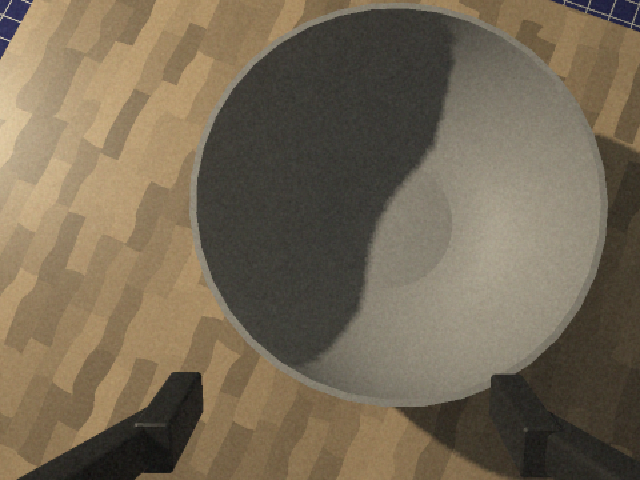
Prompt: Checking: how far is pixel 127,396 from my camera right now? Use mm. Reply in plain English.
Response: 294 mm or so.

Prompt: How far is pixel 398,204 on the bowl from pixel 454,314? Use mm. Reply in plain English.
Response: Looks like 66 mm.

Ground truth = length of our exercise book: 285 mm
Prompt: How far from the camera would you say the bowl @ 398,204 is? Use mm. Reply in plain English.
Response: The bowl @ 398,204 sits about 300 mm away.

